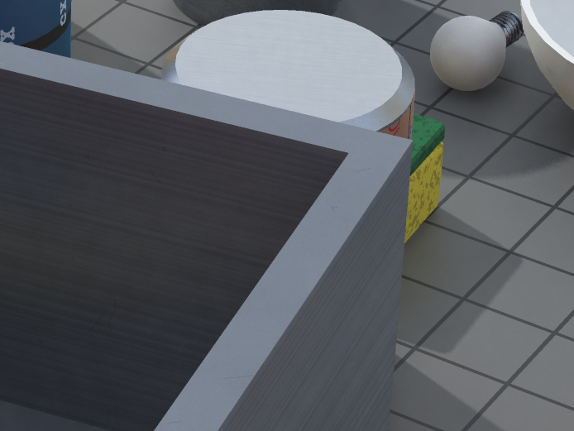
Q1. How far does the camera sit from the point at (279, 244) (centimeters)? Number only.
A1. 83.1

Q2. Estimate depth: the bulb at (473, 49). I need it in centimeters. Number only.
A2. 105.2

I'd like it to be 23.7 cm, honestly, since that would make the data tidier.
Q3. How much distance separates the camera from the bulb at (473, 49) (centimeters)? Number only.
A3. 105.2

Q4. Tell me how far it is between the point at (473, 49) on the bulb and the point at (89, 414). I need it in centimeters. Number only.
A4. 23.7

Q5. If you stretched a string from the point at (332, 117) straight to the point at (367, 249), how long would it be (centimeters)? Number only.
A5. 5.9

